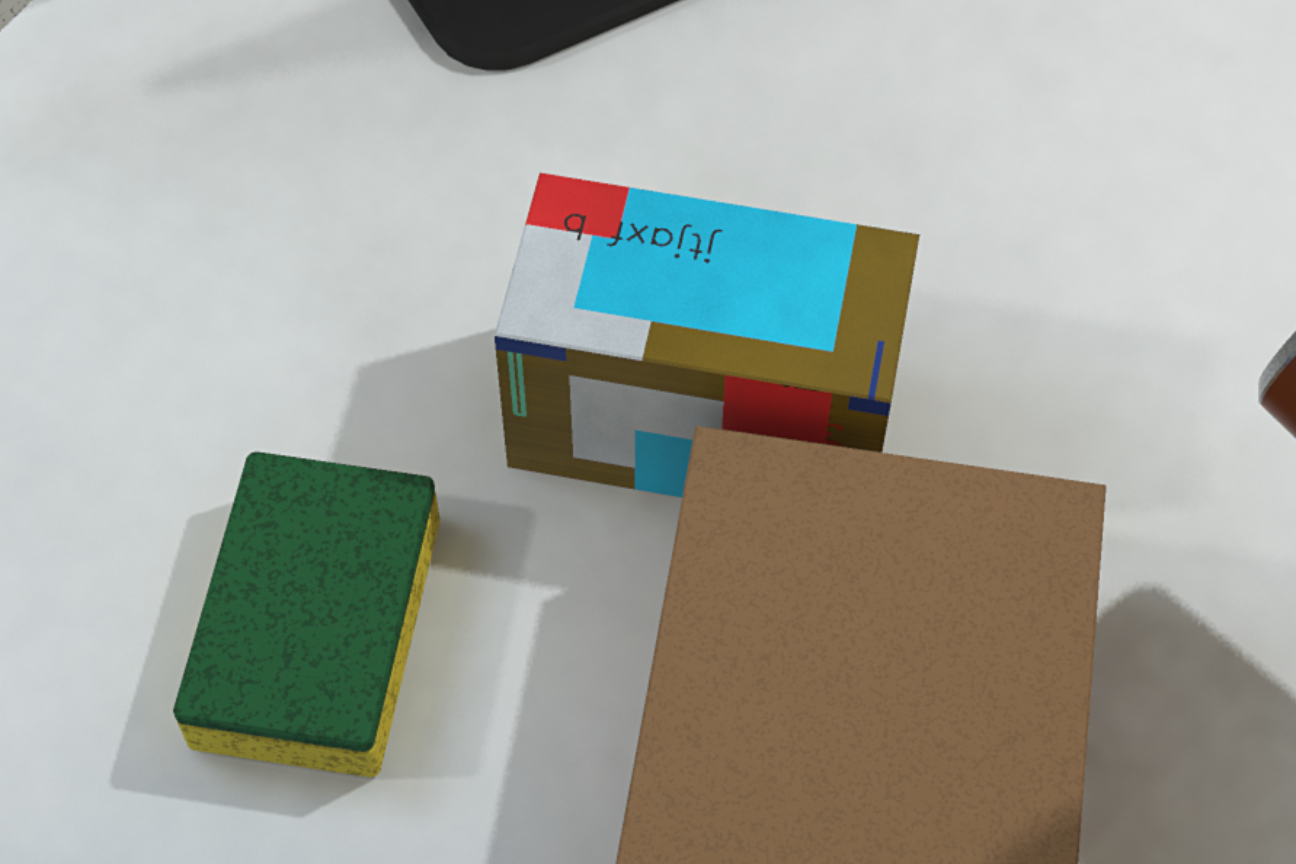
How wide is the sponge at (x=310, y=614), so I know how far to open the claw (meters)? 0.065
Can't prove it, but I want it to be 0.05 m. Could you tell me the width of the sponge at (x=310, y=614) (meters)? 0.065
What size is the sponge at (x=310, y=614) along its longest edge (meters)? 0.098
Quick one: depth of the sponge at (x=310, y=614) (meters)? 0.699
